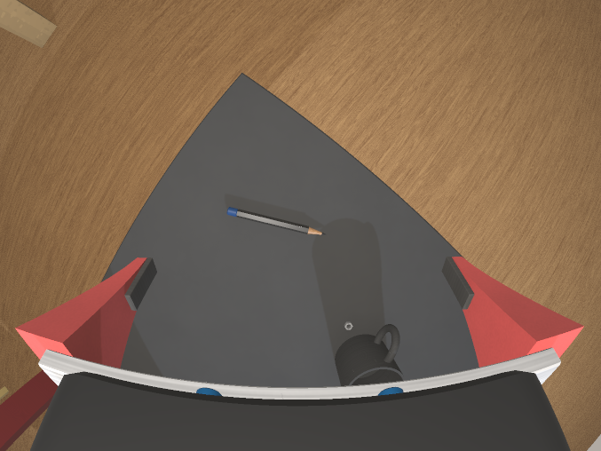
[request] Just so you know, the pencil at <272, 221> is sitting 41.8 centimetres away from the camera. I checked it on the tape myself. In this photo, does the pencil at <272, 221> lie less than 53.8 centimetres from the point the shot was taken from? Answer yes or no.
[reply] yes
